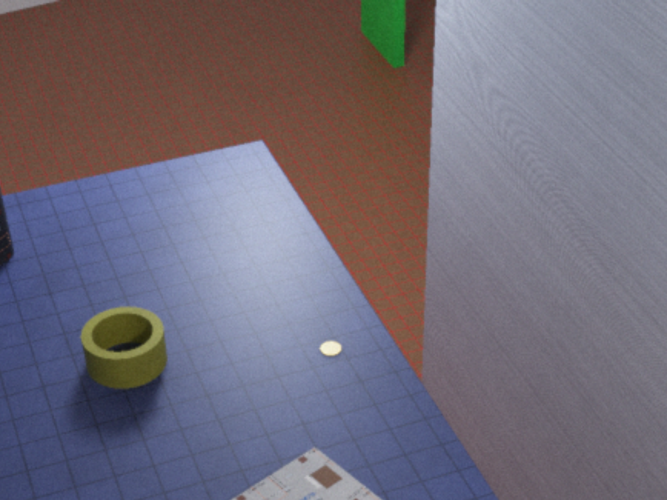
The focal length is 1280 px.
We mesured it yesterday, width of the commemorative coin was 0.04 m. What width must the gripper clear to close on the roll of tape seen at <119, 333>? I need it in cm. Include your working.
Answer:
Distance ≈ 156.1 cm
Edges: (85, 354), (165, 340)
Size in pixels = √((165 - 85)² + (354 - 340)²) = 81 px
Real size = distance × size in pixels / focal length = 156.1 × 81 / 1280 = 9.9 cm
